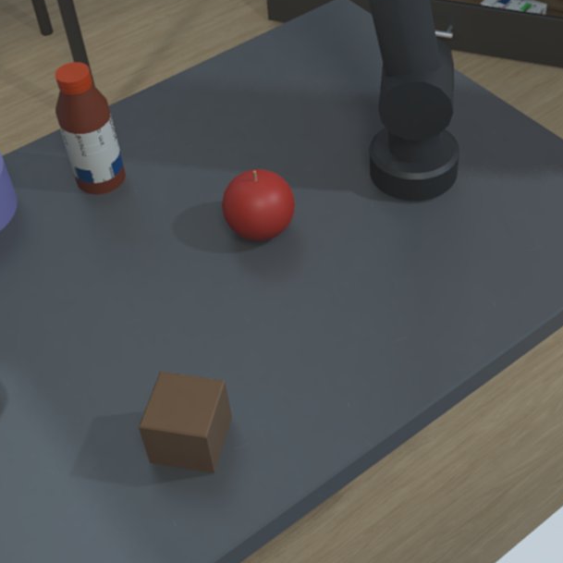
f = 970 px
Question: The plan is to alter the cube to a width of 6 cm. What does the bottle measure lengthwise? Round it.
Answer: About 13 cm.

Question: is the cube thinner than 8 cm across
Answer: Yes.

